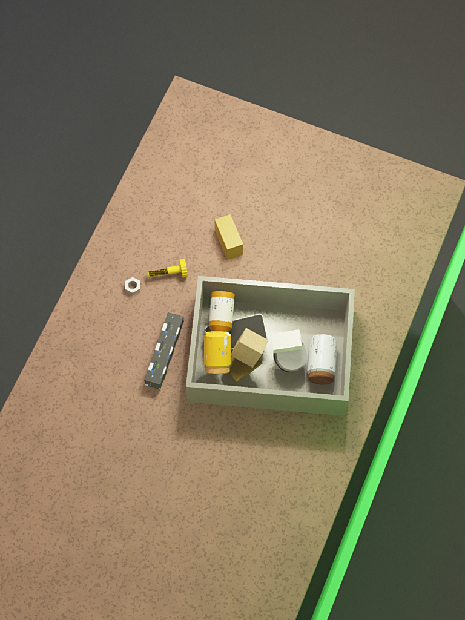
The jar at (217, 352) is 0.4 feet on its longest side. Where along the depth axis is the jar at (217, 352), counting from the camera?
around 11.3 feet

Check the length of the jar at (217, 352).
0.4 feet

